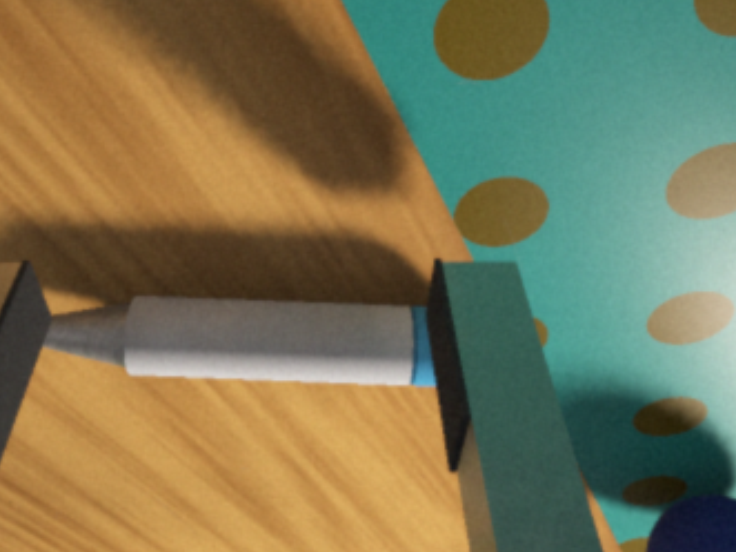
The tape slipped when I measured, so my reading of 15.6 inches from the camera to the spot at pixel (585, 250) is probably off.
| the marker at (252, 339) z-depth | 5.4 inches |
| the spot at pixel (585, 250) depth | 5.6 inches |
